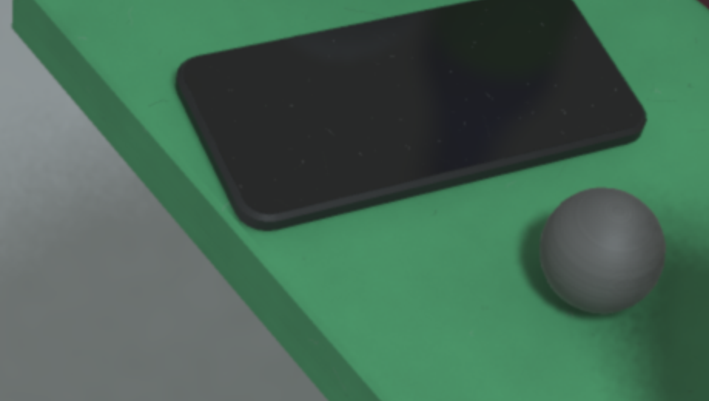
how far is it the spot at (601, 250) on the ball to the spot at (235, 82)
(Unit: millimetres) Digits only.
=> 139
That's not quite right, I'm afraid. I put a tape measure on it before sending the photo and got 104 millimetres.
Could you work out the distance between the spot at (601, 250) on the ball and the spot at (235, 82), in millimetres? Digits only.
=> 104
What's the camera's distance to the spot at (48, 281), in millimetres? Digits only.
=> 1138
